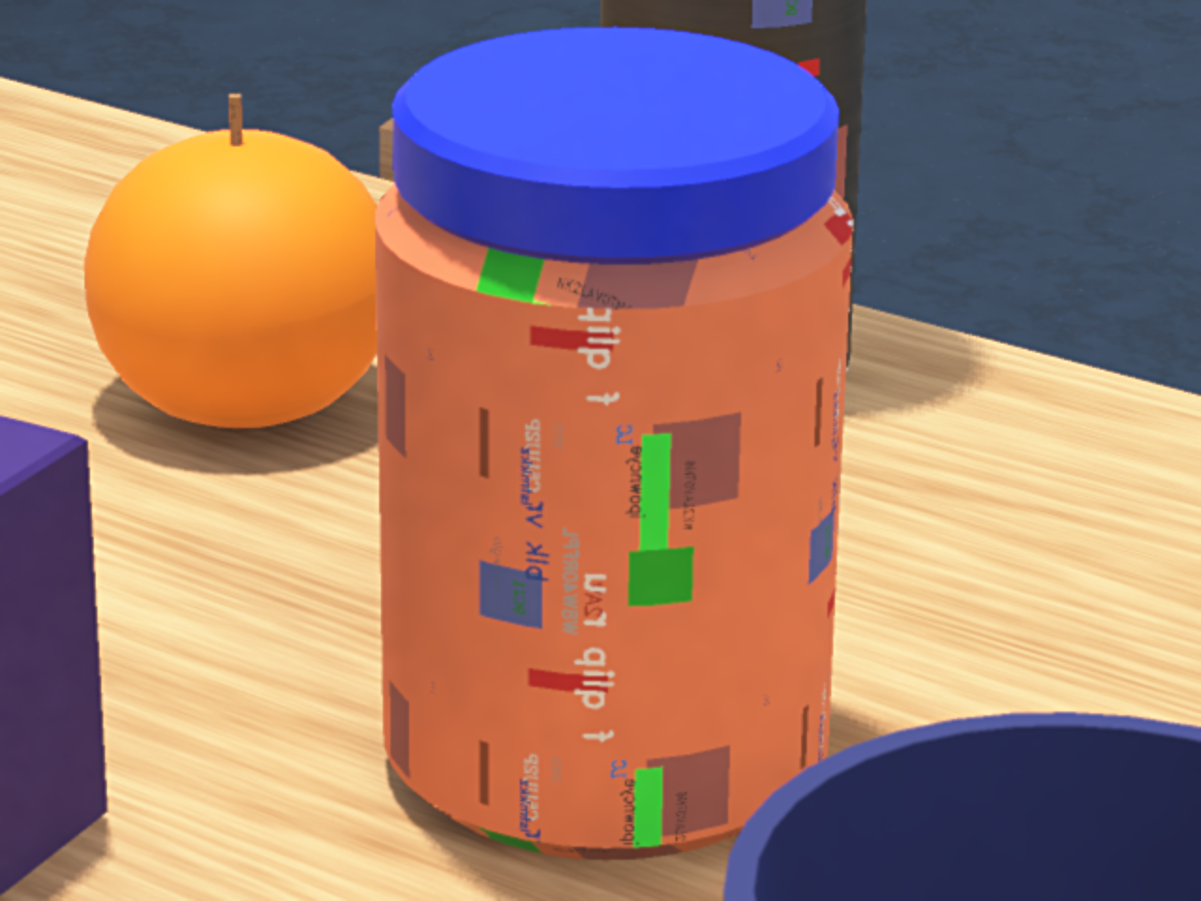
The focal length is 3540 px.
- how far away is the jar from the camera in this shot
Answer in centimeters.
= 53
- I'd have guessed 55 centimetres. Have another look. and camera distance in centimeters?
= 53
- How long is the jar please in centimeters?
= 13.3
